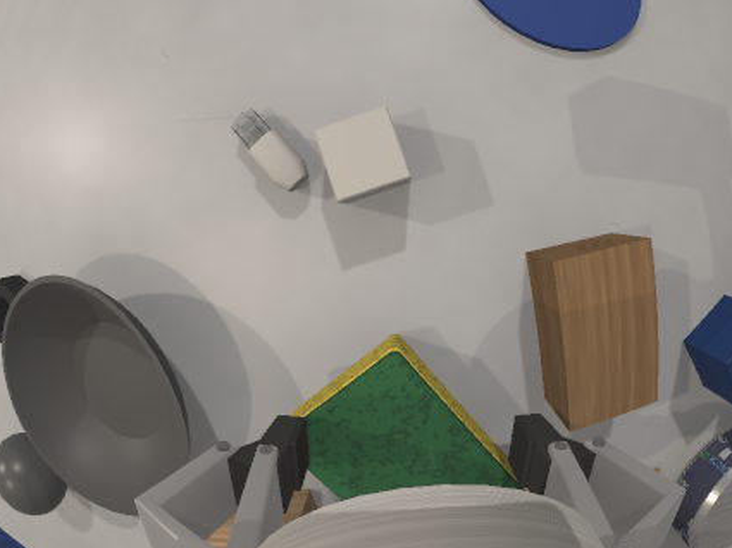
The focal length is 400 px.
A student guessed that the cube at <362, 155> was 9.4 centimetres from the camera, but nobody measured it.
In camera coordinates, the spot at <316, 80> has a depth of 15.9 centimetres.
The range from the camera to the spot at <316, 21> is 15.5 centimetres.
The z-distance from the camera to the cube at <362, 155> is 13.6 centimetres.
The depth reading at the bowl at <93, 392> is 18.9 centimetres.
